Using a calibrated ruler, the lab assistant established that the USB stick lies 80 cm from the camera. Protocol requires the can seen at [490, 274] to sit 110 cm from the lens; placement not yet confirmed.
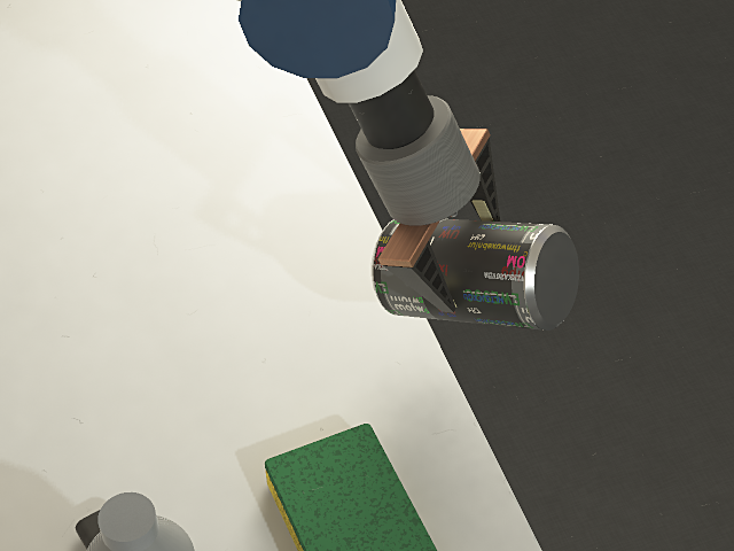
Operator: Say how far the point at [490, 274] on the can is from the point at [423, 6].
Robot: 186 cm
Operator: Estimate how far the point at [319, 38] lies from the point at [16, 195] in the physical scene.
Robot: 43.1 cm
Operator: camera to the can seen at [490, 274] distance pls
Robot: 92.1 cm
